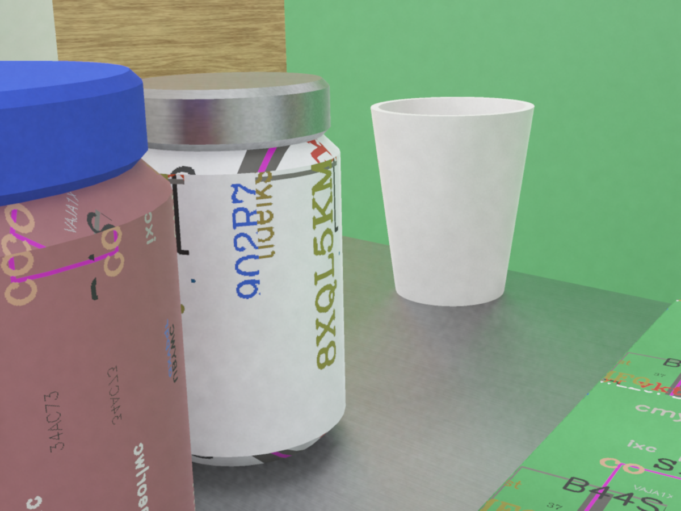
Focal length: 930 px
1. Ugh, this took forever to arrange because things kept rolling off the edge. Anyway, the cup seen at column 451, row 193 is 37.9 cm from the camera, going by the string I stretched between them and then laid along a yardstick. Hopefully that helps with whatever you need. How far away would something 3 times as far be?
113.7 cm
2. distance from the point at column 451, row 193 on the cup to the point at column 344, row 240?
roughly 13.8 cm
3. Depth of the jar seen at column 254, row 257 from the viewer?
roughly 24.5 cm
